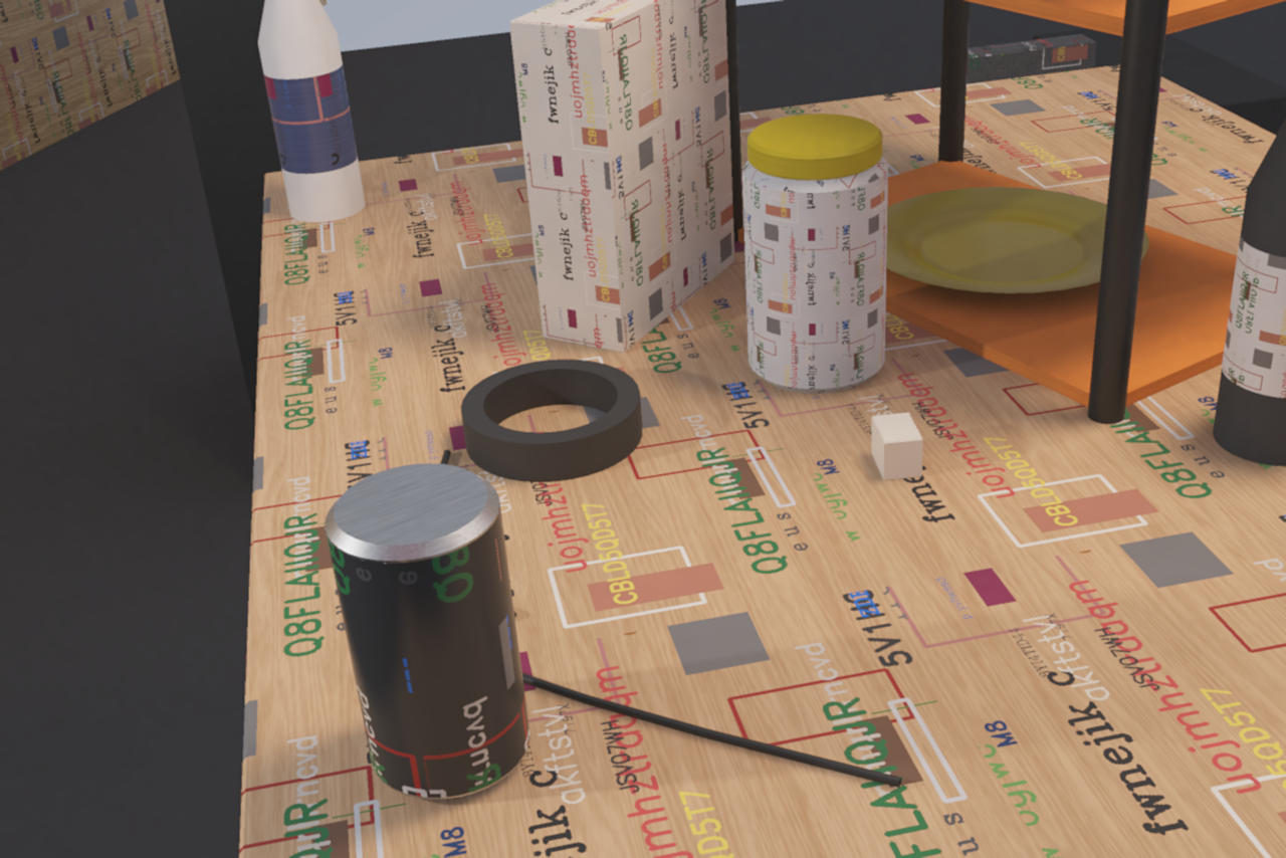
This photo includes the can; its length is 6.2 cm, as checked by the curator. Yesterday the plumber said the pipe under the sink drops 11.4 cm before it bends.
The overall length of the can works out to 6.2 cm.
